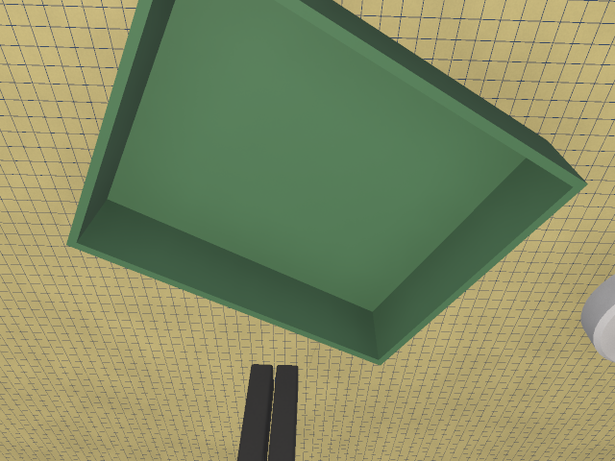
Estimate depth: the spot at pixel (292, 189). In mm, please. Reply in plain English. Around 236 mm.
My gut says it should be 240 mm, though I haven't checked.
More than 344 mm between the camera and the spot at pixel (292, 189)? No.
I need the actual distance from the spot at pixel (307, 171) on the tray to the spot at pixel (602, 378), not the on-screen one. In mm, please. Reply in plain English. About 296 mm, straight-line.
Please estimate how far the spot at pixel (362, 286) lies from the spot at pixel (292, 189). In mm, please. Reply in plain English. They're about 85 mm apart.
